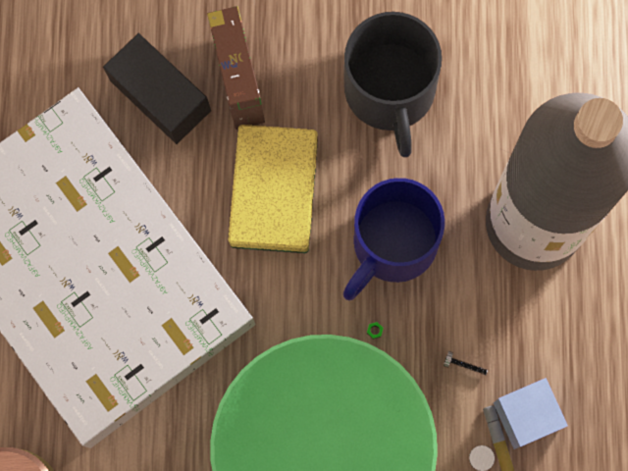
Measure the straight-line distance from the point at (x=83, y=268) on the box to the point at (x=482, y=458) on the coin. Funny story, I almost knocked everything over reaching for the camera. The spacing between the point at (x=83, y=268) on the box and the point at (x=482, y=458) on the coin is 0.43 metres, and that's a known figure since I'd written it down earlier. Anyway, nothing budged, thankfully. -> 0.43 metres
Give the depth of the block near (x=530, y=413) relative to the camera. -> ~1.29 metres
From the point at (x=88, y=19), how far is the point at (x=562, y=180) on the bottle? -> ~0.58 metres
